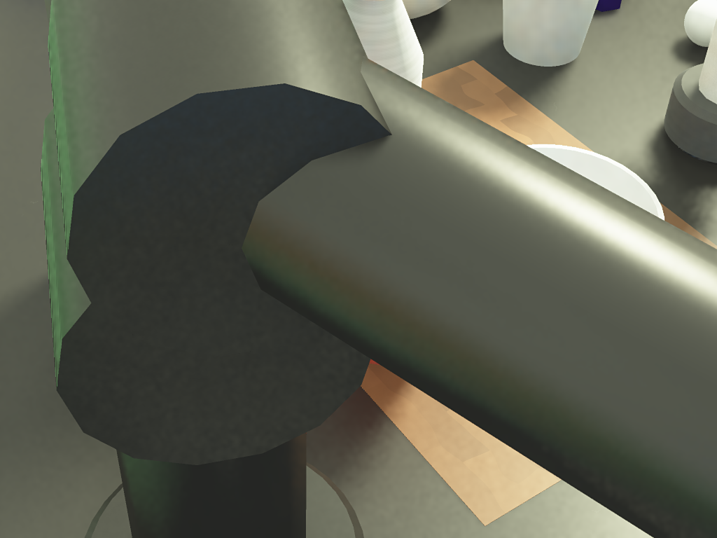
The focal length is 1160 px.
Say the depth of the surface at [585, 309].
Roughly 25.4 cm.
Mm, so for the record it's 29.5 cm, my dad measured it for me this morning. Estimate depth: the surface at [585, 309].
29.5 cm.
